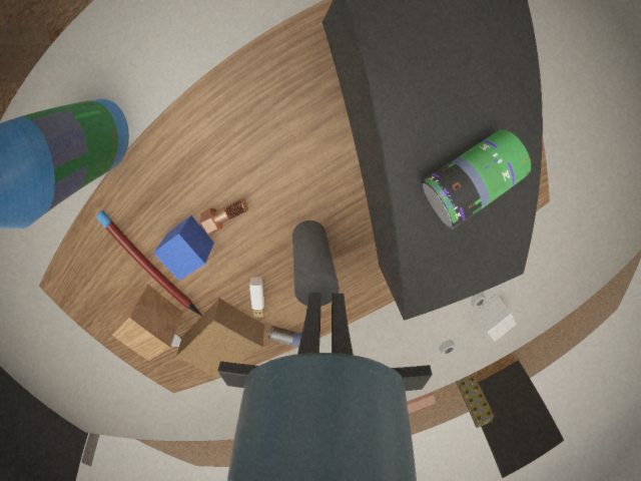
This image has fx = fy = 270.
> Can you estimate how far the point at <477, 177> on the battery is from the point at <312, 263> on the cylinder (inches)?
3.8
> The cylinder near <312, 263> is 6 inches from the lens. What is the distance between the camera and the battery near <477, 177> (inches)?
3.8
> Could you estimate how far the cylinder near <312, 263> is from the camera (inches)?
6
